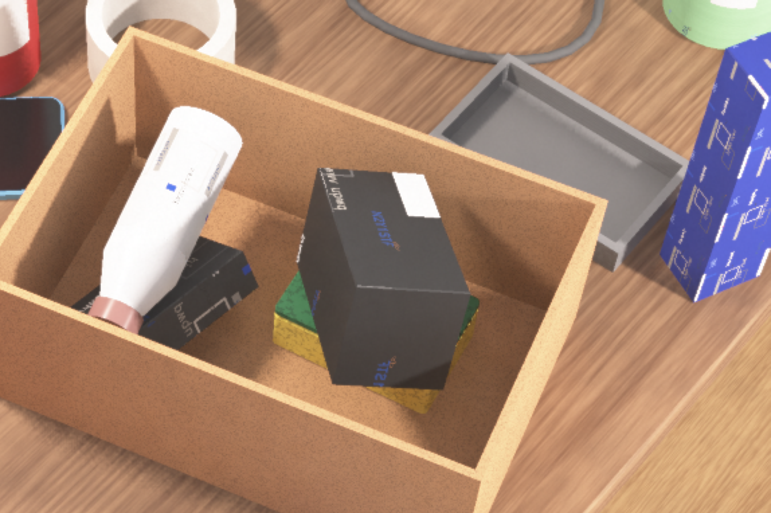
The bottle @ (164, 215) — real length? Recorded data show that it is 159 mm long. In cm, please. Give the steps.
Actual size = 15.9 cm (from the question)
Answer: 15.9 cm
